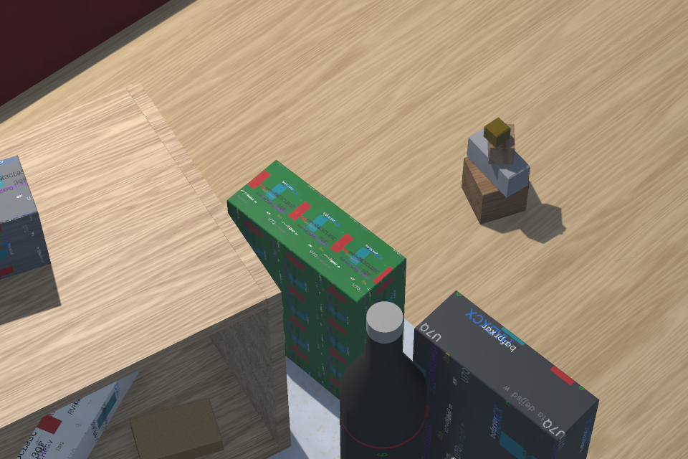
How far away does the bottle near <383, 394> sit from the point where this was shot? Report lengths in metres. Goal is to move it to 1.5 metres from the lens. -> approx. 1.48 metres
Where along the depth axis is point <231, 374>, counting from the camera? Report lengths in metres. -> approx. 1.73 metres
